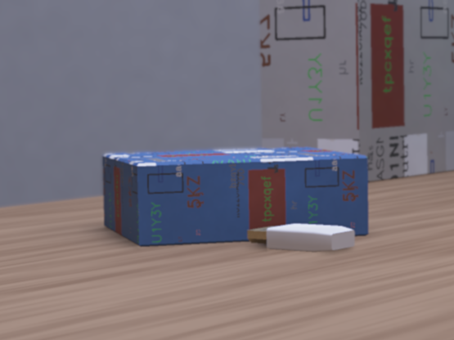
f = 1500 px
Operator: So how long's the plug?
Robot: 3.7 centimetres
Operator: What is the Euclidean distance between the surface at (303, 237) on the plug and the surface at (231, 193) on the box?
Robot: 4 centimetres
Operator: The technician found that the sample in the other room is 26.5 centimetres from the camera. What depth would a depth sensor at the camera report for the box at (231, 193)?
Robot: 51.7 centimetres
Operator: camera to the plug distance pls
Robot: 48.8 centimetres
